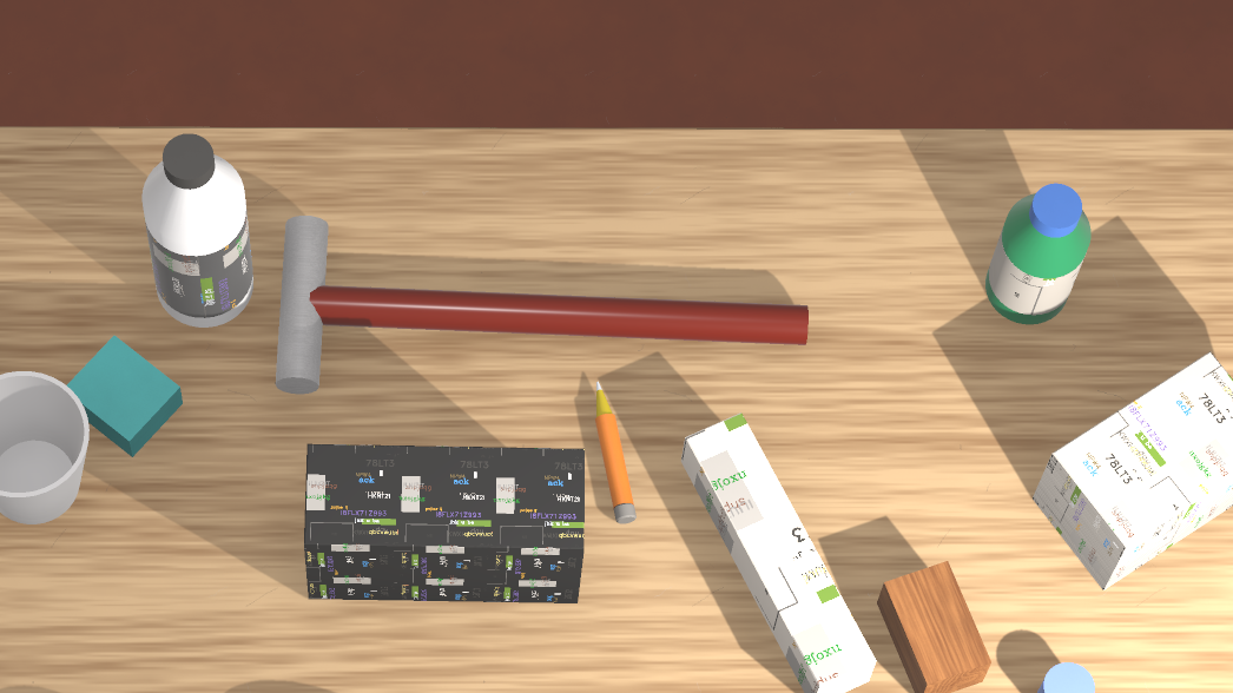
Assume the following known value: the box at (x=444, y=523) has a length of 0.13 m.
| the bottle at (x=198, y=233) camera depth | 1.7 m |
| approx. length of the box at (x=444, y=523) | 0.13 m |
